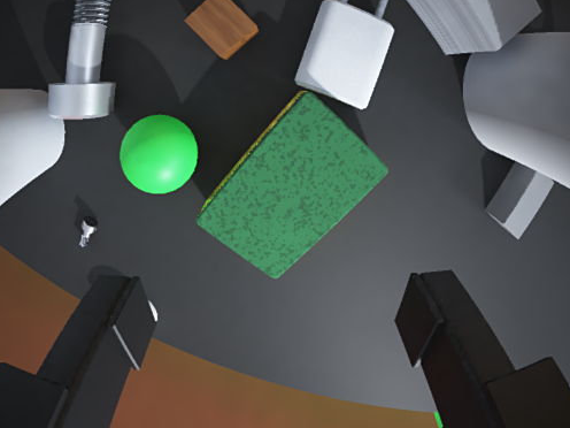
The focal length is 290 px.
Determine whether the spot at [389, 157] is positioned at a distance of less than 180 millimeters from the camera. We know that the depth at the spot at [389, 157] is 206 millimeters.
no
